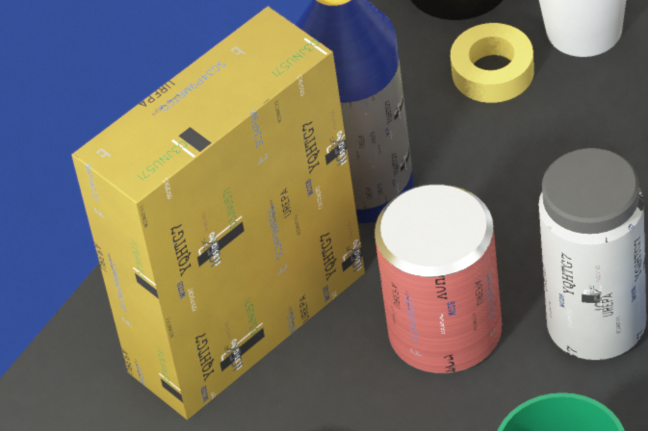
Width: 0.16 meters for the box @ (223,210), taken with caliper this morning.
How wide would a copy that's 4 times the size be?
0.64 meters
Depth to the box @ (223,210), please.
approximately 1.58 meters
